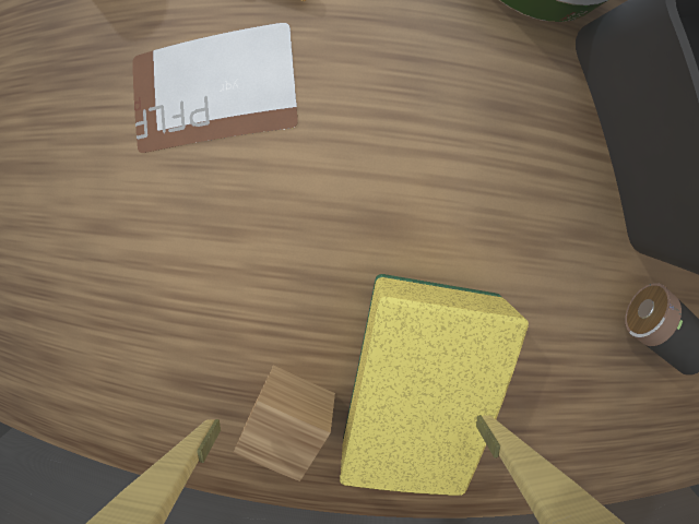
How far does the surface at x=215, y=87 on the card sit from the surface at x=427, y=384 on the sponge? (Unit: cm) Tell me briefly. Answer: Looks like 17cm.
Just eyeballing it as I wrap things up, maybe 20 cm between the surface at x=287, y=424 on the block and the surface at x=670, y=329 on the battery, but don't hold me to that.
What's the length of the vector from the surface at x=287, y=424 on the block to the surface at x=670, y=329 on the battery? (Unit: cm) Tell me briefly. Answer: roughly 20.2cm
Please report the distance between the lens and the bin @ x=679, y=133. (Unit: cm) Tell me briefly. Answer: It's about 12.1cm away.
